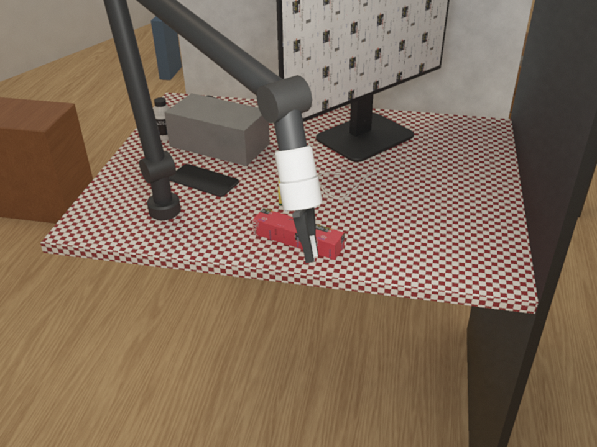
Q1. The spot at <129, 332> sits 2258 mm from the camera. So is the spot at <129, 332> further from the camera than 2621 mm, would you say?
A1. No

